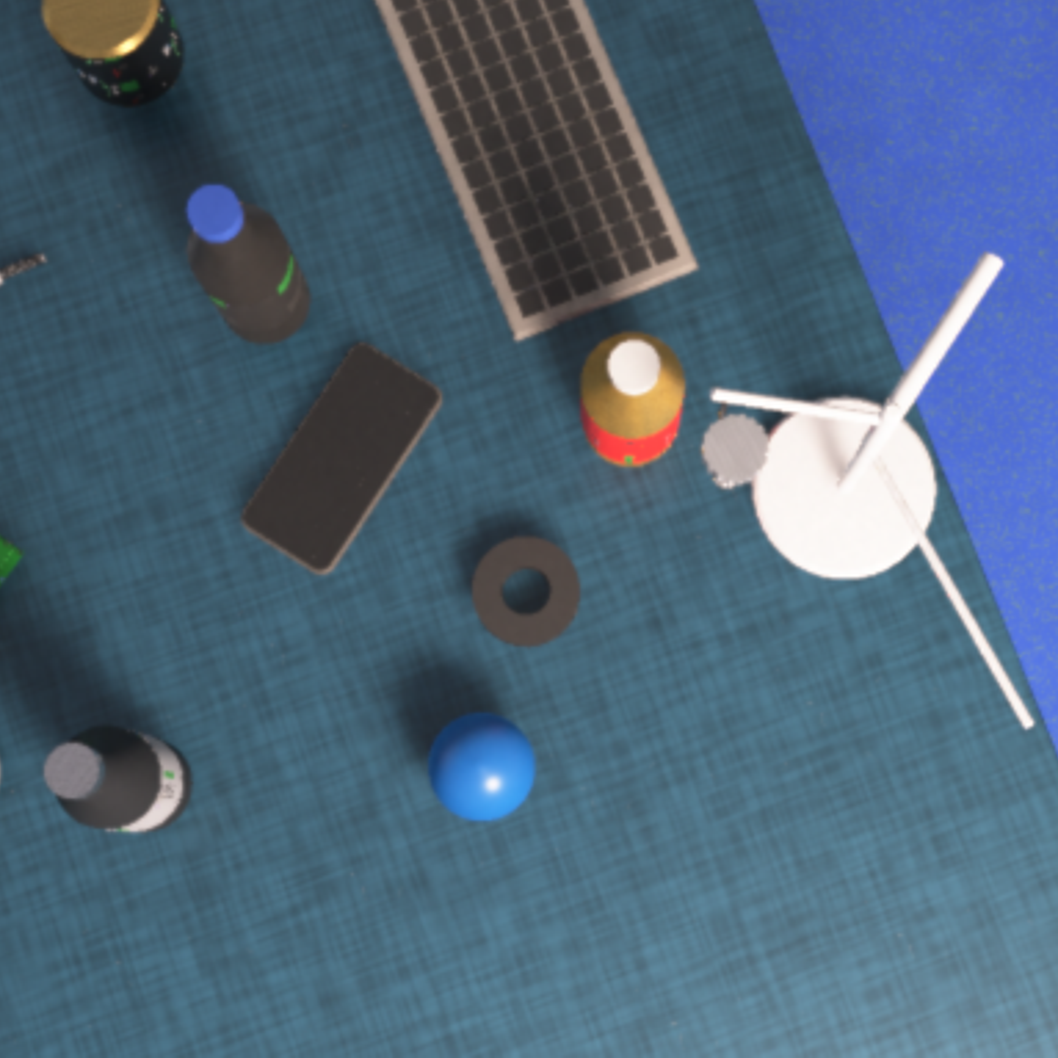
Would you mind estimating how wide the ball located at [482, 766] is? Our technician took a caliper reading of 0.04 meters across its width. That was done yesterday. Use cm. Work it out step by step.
True size = 4.0 cm (given)
There's nothing to calculate: the width is 4.0 cm.
